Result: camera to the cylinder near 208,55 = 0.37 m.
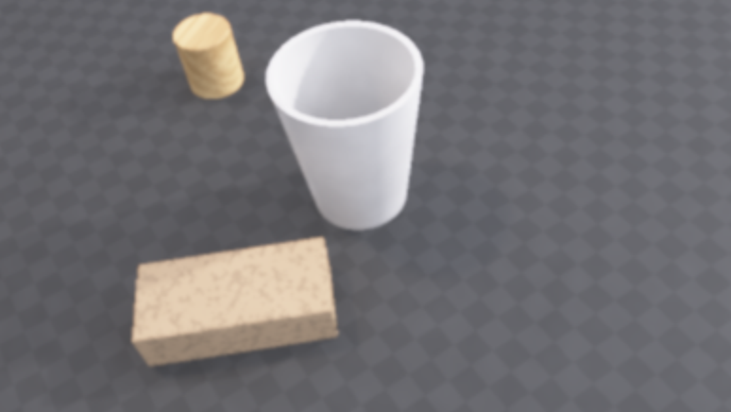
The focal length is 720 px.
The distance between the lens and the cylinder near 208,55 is 0.37 m.
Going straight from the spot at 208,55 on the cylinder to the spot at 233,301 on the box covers 0.15 m.
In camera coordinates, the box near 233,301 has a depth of 0.28 m.
